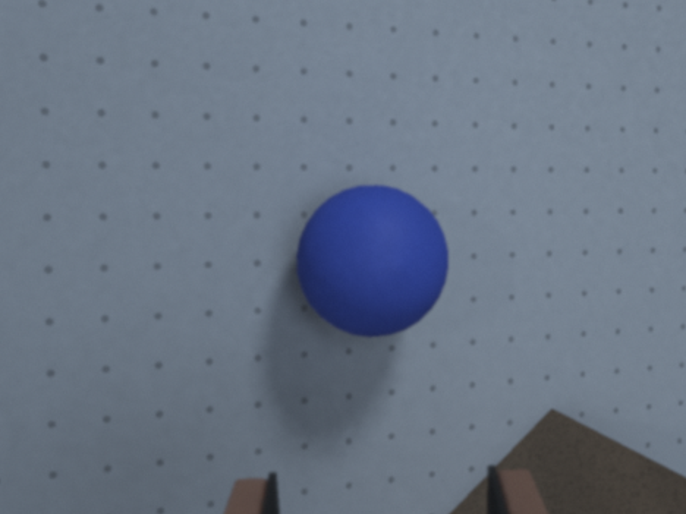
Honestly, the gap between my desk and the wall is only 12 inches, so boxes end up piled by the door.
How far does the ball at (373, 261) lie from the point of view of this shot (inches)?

7.5

